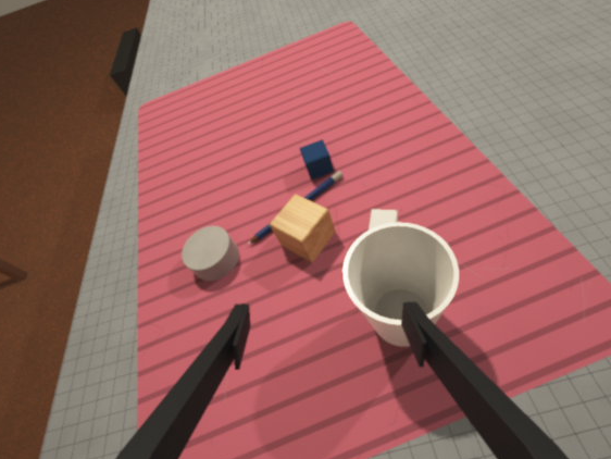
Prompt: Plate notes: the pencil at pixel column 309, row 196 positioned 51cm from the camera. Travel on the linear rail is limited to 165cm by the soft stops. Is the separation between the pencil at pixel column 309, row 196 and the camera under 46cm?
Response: no

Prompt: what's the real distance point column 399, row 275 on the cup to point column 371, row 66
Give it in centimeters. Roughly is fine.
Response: 47cm

